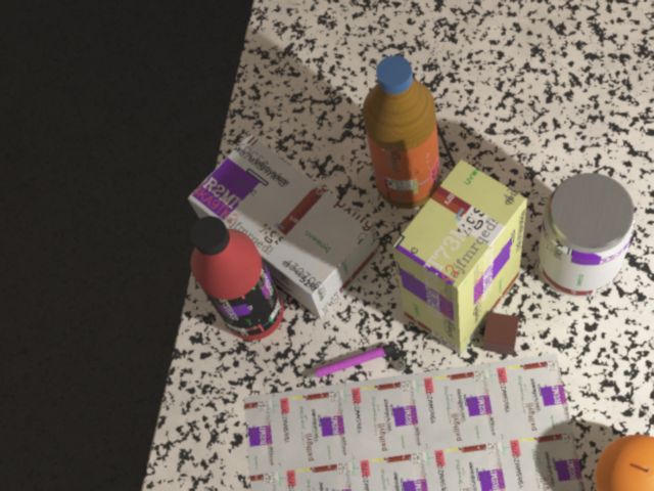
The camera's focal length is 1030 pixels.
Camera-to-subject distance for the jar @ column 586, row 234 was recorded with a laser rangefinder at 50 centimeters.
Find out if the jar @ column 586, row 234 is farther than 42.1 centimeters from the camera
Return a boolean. True
